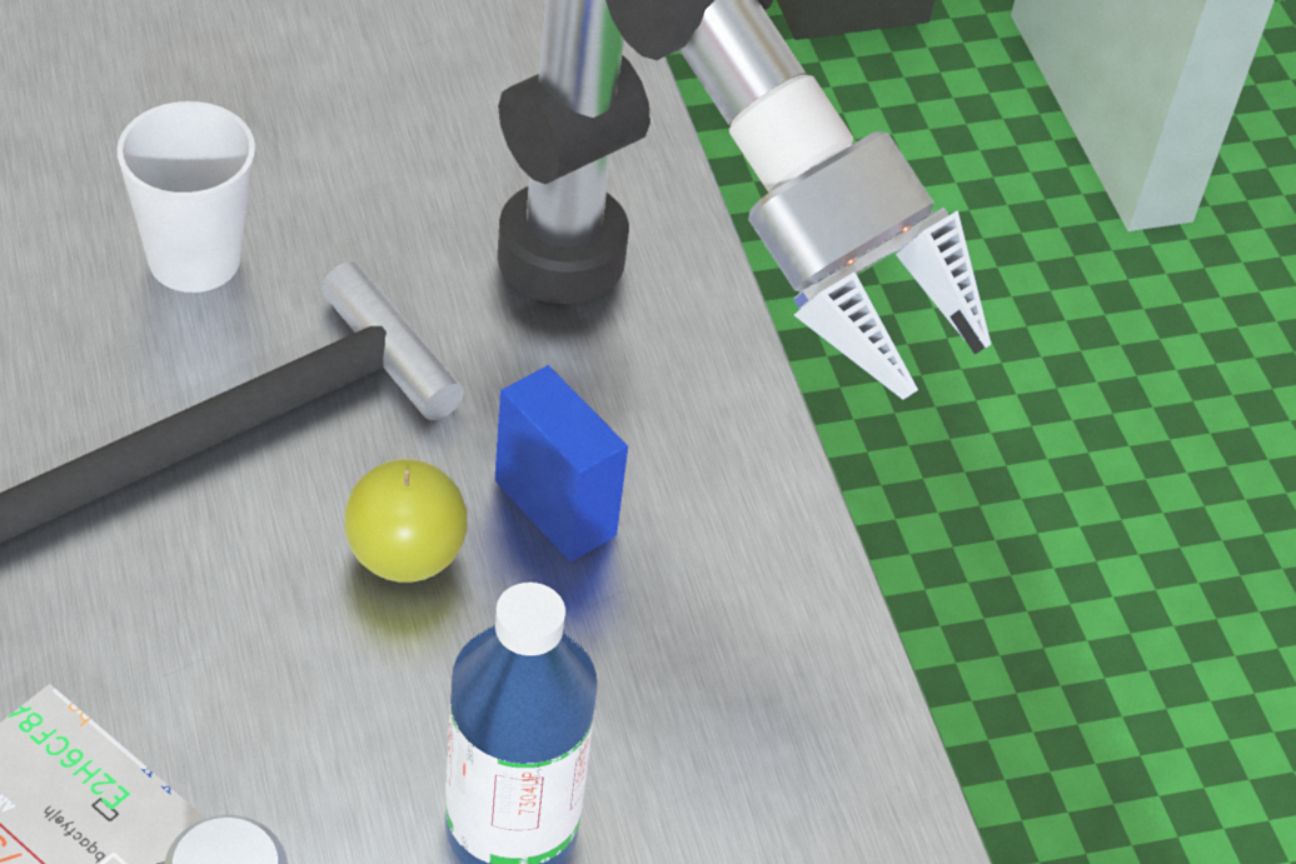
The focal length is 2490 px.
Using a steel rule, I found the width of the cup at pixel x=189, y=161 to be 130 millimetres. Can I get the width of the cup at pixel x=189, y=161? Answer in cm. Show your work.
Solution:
True span = 13.0 cm (as stated)
No estimate is needed, so the answer is 13.0 cm.
